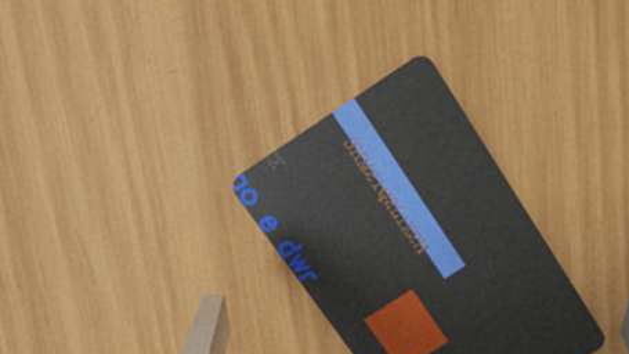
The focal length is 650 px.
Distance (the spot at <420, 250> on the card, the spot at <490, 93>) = 4 centimetres
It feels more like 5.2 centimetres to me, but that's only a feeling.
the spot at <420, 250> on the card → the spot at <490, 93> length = 4 centimetres
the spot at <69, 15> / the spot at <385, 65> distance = 6.9 centimetres
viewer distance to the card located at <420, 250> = 15.3 centimetres
